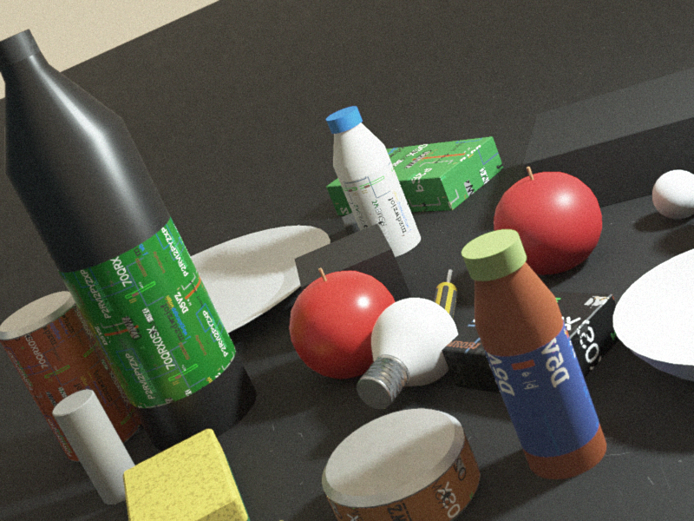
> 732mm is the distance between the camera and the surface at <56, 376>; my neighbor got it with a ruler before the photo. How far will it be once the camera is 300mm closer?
432mm
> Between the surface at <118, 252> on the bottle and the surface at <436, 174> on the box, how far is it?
386mm
